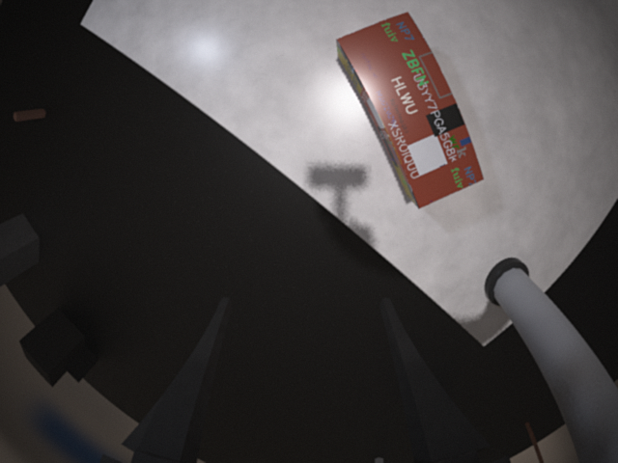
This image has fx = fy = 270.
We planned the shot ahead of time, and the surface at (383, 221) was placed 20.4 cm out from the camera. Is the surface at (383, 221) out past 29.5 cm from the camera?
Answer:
no
